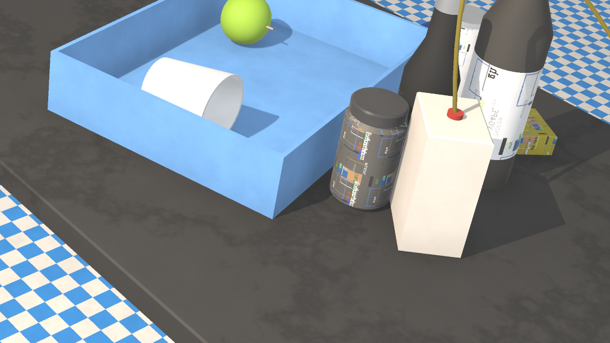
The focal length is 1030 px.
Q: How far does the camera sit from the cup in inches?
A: Maybe 43.2 inches.
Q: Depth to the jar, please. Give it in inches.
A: I'd estimate 40.9 inches.
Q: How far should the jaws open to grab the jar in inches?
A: I'd say 2.5 inches.
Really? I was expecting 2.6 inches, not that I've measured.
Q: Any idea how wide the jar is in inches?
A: 2.5 inches, roughly.
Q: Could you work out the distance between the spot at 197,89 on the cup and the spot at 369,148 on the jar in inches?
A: Just about 7.7 inches.
